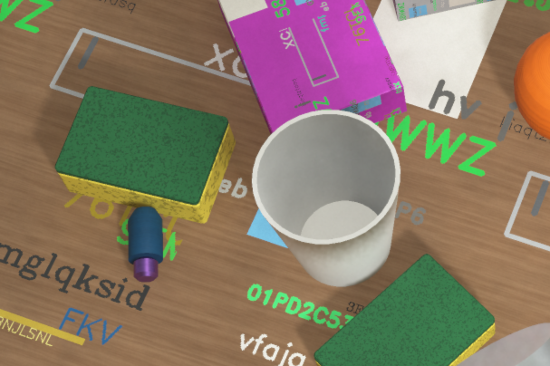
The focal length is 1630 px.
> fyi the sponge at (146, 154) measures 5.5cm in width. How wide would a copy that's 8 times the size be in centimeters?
It works out to 44cm.
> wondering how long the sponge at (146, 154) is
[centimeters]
8.2cm.
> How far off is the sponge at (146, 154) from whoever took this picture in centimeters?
It's 82.8cm away.
